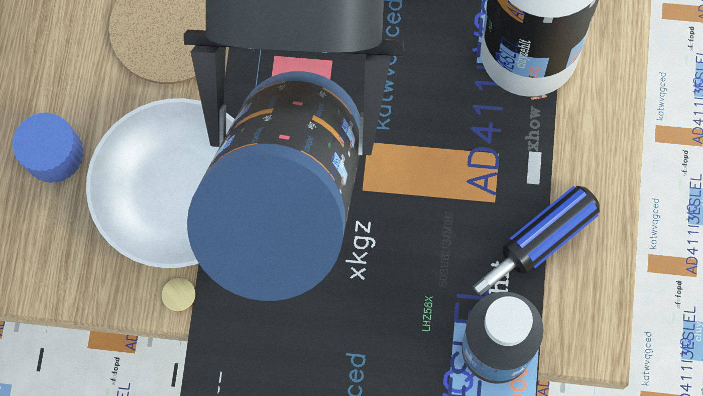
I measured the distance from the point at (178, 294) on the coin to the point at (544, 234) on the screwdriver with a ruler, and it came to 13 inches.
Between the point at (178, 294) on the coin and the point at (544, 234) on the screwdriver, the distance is 13 inches.
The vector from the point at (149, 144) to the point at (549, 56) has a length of 14.7 inches.
